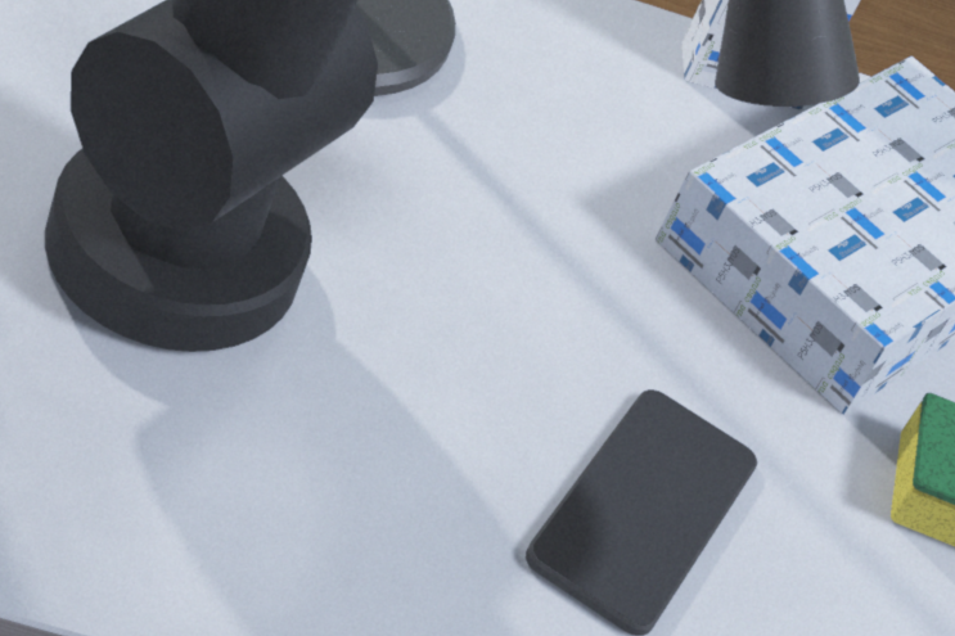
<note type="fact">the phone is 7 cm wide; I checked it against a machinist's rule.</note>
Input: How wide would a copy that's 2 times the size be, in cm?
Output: 14
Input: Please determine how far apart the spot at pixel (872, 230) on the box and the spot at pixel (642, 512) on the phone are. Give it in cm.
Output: 24
